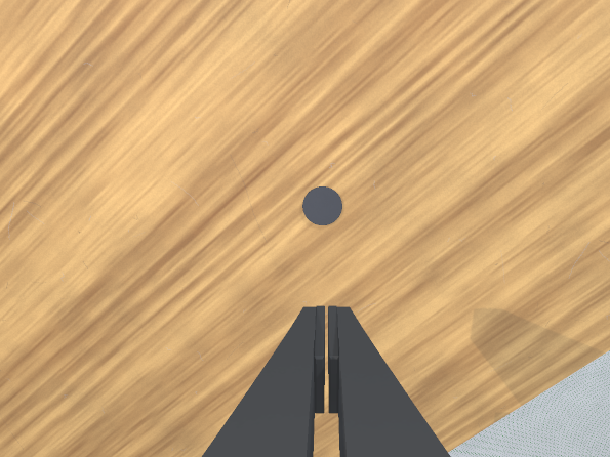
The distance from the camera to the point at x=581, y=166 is 0.2 metres.
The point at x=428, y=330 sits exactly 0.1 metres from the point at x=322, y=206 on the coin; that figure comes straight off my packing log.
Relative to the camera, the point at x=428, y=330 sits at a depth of 0.24 metres.
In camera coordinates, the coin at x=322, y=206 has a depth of 0.22 metres.
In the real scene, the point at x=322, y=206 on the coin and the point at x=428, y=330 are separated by 0.1 metres, point to point.
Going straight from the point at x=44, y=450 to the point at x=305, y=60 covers 0.31 metres.
